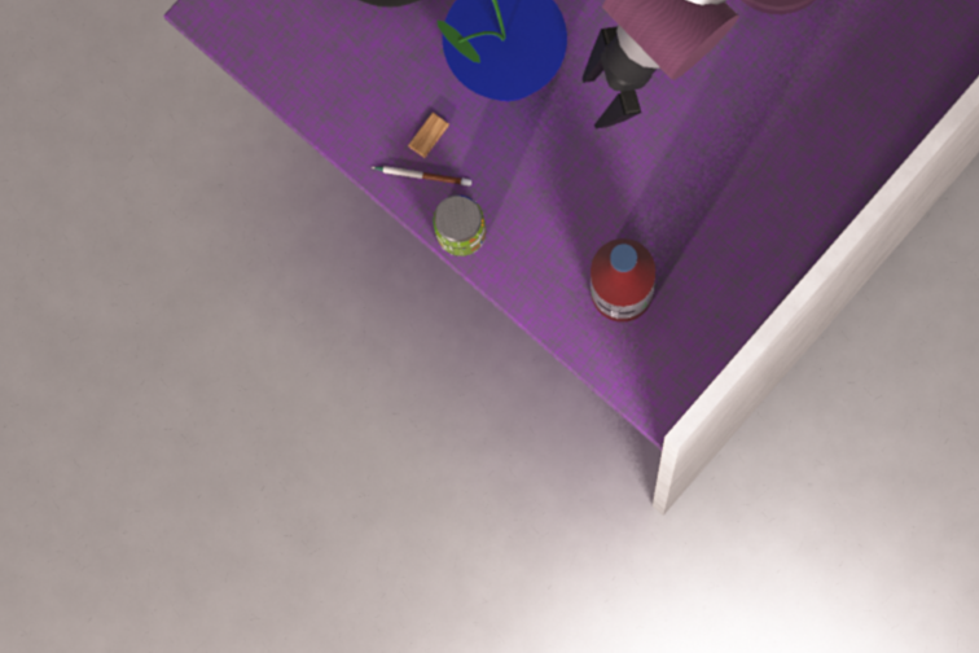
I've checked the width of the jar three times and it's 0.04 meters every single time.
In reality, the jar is 0.04 meters wide.
